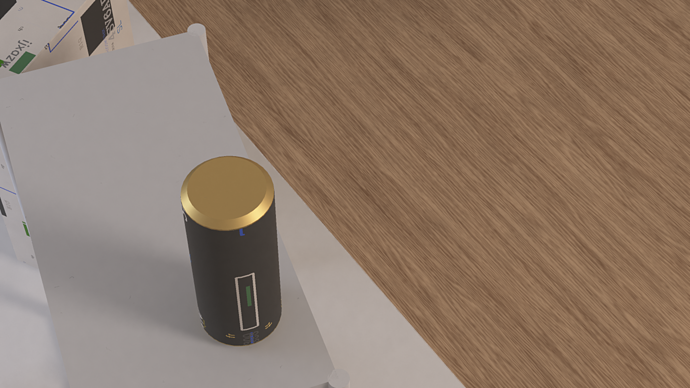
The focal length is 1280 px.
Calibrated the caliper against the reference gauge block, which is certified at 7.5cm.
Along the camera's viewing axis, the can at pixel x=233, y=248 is 72.7cm out.
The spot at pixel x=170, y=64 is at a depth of 96.5cm.
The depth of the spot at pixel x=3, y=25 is 107.4cm.
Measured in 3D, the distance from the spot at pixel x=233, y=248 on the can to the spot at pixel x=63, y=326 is 16.2cm.
